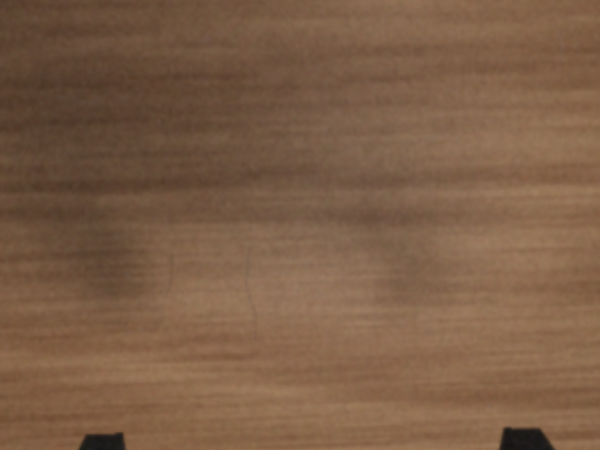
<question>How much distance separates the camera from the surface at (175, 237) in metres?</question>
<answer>0.163</answer>
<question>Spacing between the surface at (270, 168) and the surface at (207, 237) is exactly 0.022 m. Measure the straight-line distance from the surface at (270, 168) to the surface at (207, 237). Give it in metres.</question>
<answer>0.022</answer>
